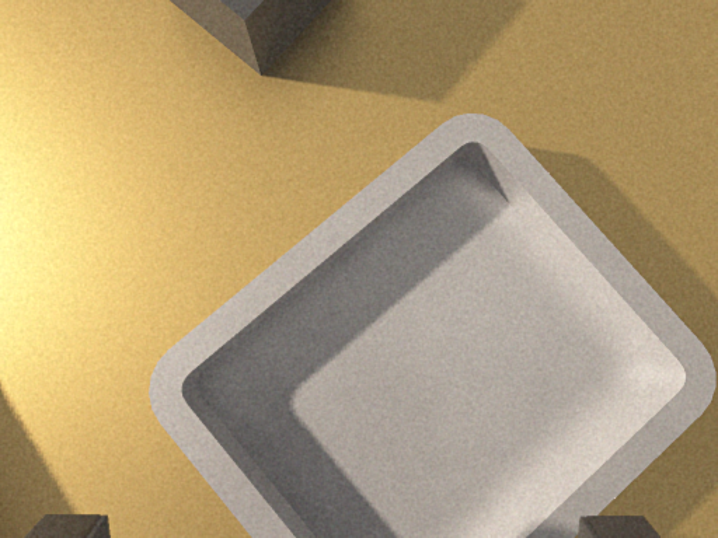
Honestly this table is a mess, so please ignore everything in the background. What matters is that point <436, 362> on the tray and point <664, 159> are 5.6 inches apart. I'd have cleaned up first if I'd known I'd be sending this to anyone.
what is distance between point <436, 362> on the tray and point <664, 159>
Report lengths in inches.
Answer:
5.6 inches
